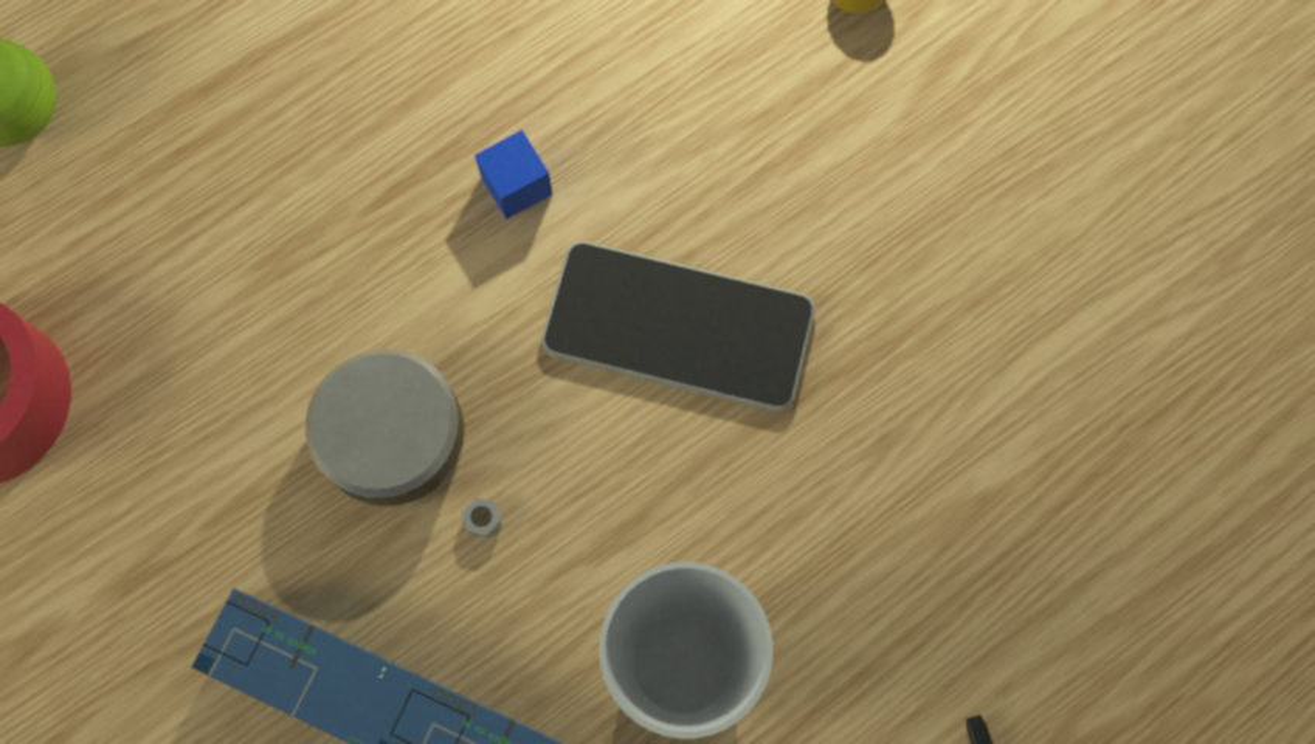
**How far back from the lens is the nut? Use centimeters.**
78.5 cm

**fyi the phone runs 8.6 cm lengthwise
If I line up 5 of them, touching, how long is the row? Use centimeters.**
43 cm

